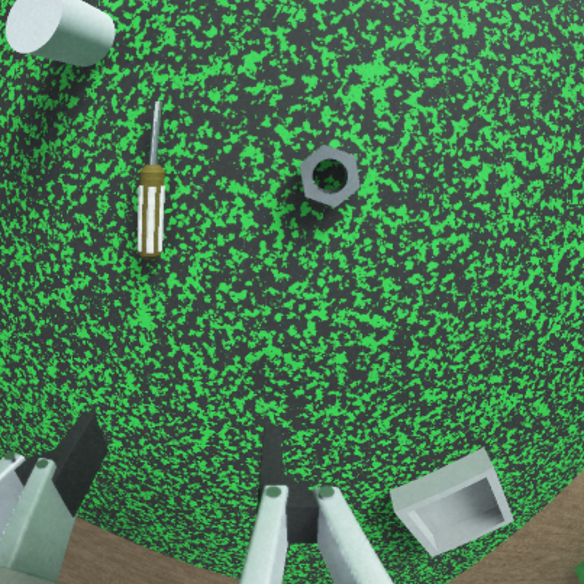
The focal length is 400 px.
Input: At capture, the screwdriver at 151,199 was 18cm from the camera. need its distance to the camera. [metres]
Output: 0.18 m
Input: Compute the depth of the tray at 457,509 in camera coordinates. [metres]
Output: 0.279 m
